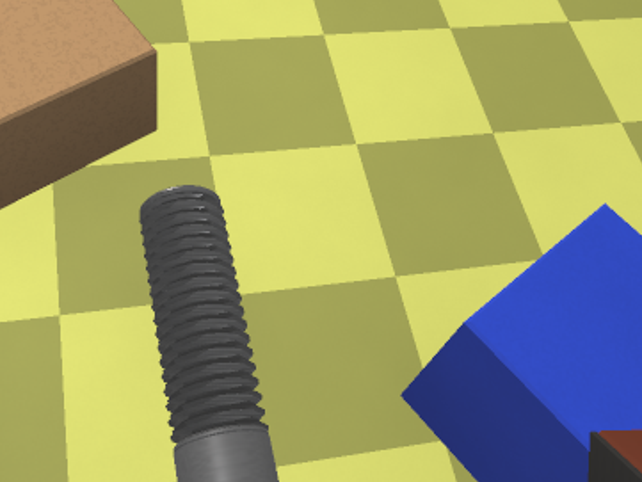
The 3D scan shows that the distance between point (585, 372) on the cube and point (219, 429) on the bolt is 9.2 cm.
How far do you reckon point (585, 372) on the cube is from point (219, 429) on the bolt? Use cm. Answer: 9.2 centimetres
